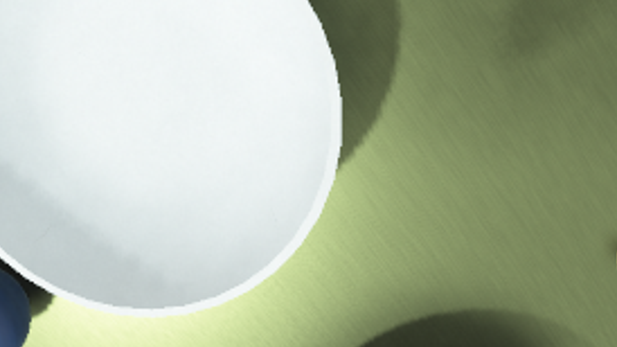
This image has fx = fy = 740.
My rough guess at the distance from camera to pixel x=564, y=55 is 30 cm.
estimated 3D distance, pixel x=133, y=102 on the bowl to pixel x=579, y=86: 15 cm
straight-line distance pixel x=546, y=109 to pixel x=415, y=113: 4.4 cm
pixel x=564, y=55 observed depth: 23.3 cm
